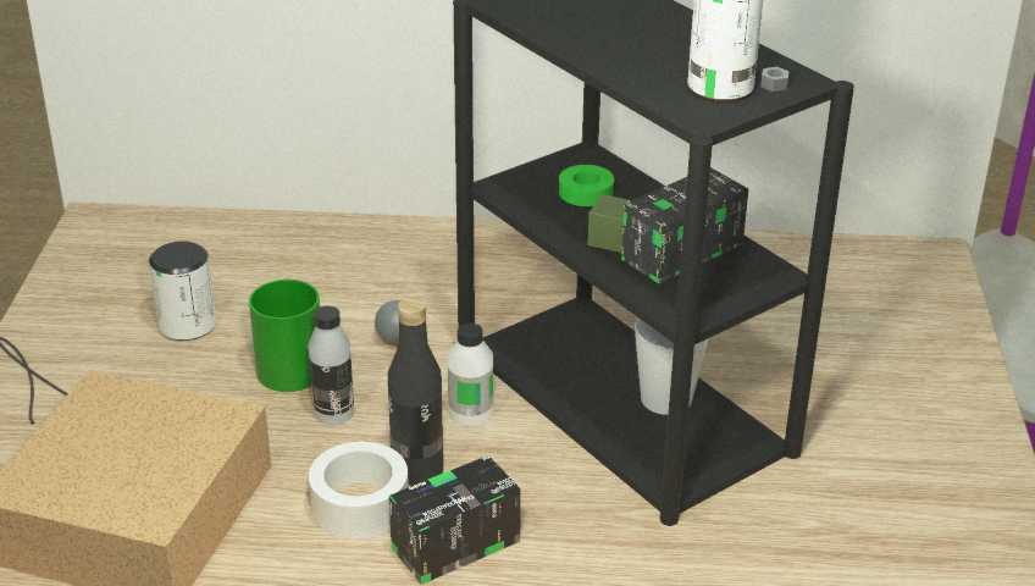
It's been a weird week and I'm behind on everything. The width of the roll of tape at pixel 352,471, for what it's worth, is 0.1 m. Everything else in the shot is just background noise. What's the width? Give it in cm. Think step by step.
Real size ≈ 10.0 cm (given)
So the width is 10.0 cm.
